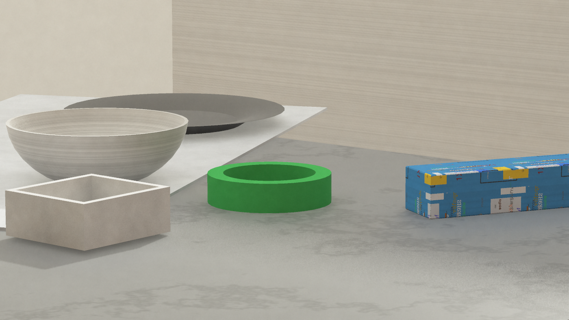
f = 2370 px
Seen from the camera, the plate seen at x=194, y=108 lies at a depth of 239 centimetres.
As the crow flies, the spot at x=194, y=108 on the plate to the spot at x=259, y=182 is 50 centimetres.
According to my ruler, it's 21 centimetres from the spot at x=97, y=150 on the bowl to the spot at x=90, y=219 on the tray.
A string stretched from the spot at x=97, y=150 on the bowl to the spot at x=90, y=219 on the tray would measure 21 centimetres.
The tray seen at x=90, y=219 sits 176 centimetres from the camera.
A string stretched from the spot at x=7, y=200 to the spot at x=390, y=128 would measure 80 centimetres.
